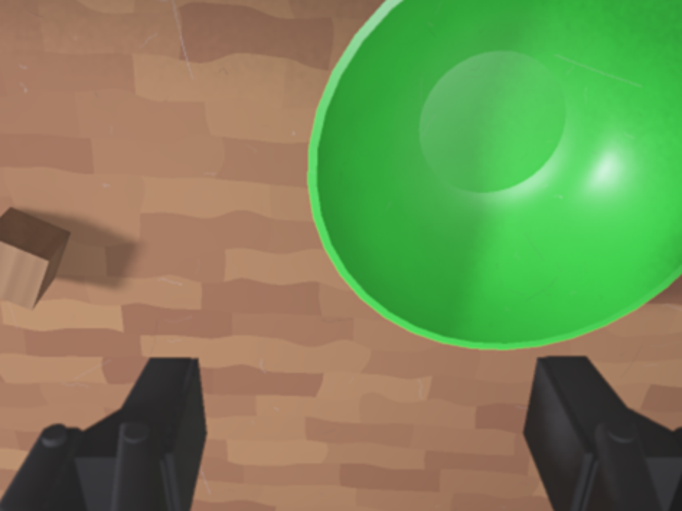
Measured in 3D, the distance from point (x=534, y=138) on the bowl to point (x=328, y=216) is 4 inches.
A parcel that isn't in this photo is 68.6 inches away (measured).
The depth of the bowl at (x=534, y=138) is 11.4 inches.
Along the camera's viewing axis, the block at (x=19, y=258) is 11.1 inches out.
